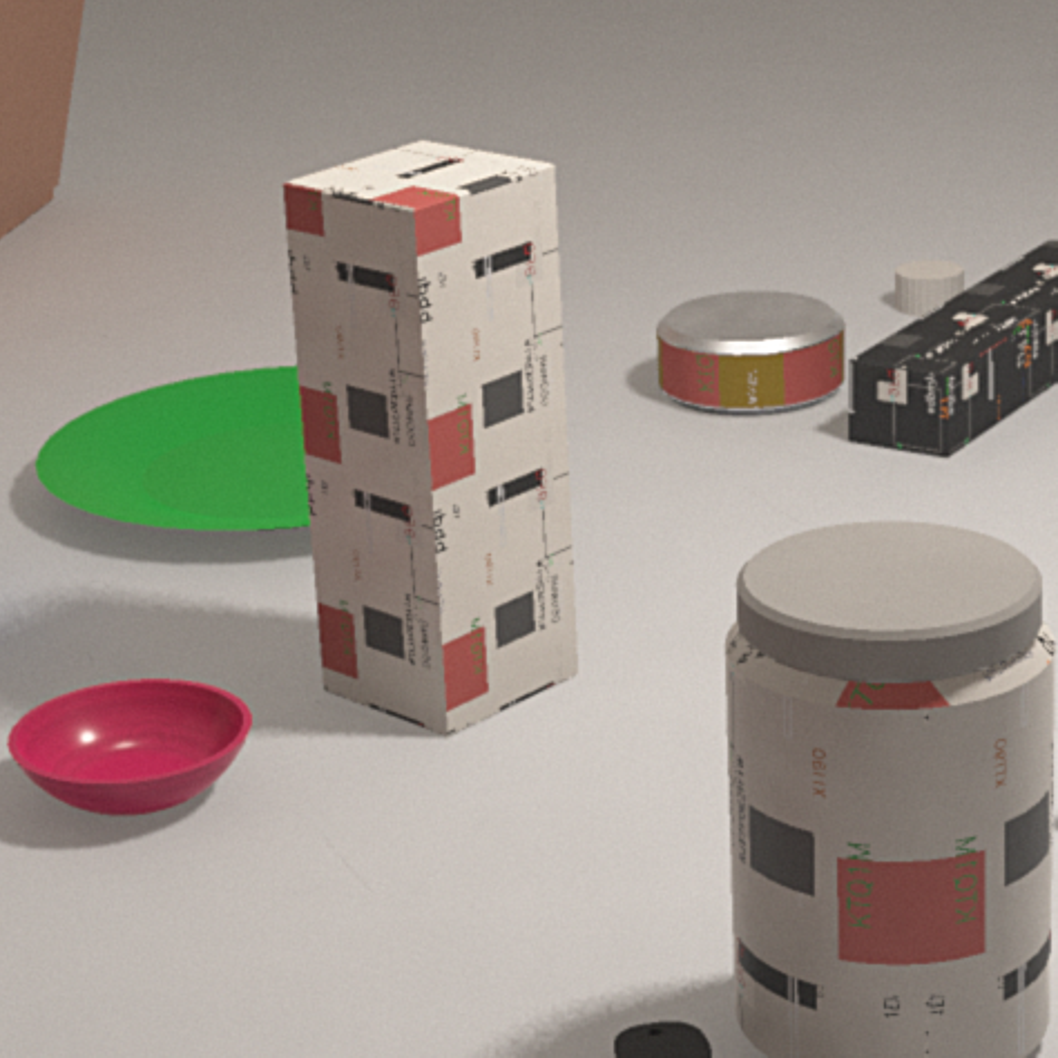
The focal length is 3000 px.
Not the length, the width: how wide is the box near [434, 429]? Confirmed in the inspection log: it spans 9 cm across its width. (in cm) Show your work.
Actual size ≈ 9.0 cm (your figure)
So the width is 9.0 cm.
